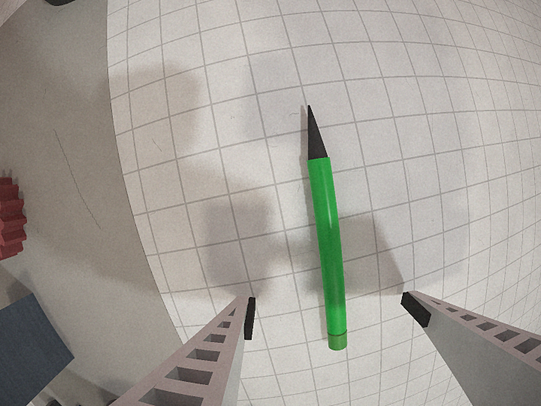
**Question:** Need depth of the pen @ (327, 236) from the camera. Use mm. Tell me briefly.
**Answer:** Around 86 mm.

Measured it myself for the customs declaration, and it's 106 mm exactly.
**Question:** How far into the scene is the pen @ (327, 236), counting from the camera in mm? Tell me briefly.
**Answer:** It's 106 mm away.

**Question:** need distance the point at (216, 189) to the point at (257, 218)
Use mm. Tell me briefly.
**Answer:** It comes to 24 mm.

